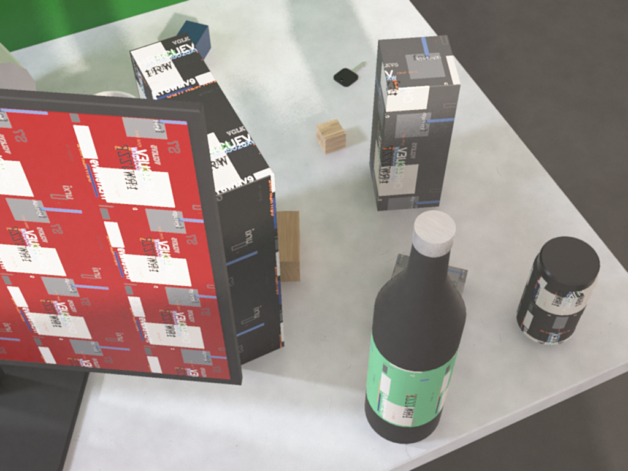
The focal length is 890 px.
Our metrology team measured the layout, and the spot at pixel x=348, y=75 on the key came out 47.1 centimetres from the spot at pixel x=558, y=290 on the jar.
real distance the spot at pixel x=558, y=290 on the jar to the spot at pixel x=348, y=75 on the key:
47.1 centimetres
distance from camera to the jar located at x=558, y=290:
89.6 centimetres
